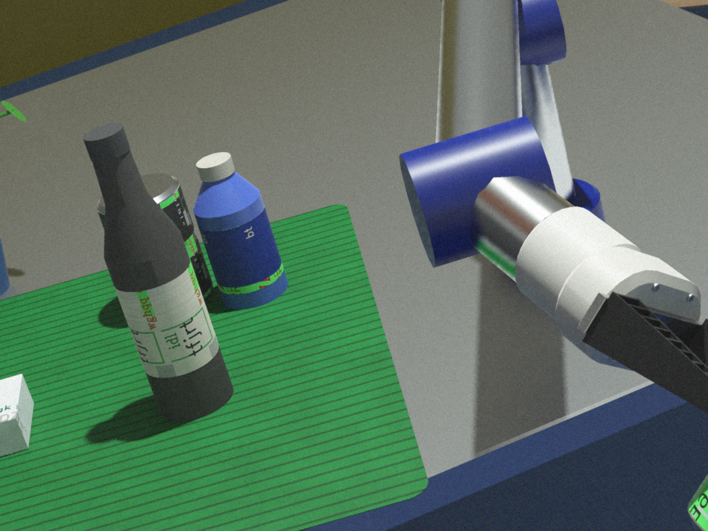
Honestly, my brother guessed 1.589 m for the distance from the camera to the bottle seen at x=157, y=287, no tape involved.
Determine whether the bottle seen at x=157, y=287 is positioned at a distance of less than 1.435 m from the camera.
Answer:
yep
